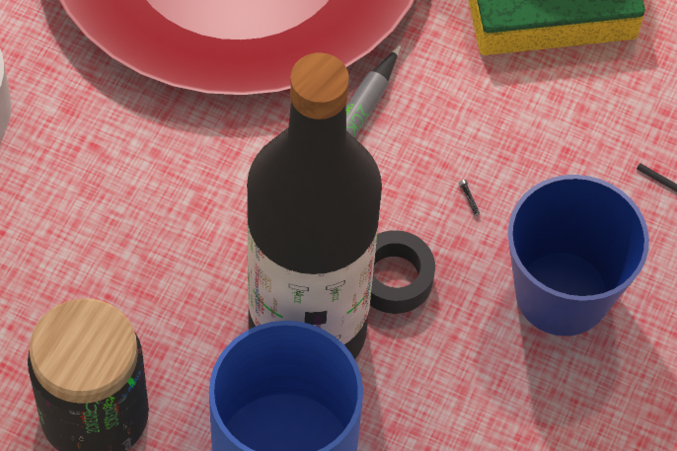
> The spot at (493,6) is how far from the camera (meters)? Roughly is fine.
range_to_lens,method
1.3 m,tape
1.3 m
